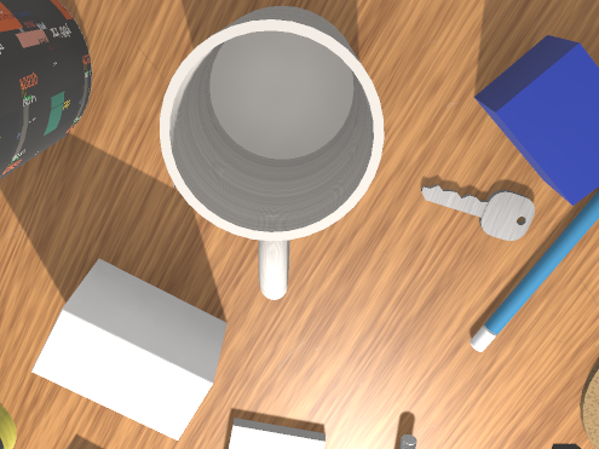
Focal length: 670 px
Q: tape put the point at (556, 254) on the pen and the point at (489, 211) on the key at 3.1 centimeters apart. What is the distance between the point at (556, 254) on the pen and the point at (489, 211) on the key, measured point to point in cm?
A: 3.1
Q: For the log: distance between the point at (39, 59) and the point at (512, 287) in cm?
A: 19.4
